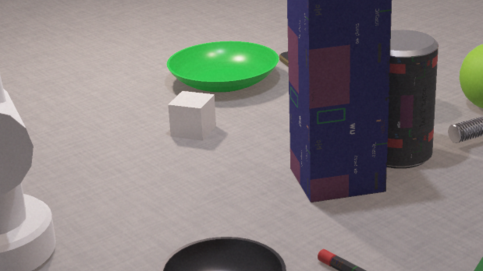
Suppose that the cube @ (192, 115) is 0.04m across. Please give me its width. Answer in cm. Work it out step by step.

Real span ≈ 4.0 cm (given)
Answer: 4.0 cm
